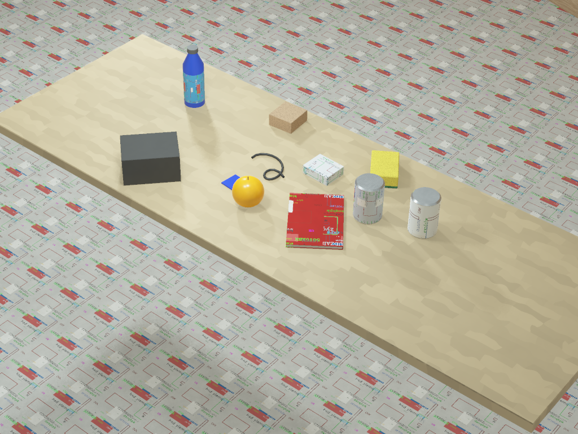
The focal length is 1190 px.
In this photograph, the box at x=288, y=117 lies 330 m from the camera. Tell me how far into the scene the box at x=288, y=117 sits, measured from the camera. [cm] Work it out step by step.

330 m can't be right, so I'll go by the picture.
Actual size: about 9.1 cm
Endpoints: (272, 111), (303, 123)
Size in pixels = sqrt((303 - 272)^2 + (123 - 111)^2) = 33 px
Depth = focal length * actual size / size in pixels = 1190 * 9.1 / 33 = 328.2 cm
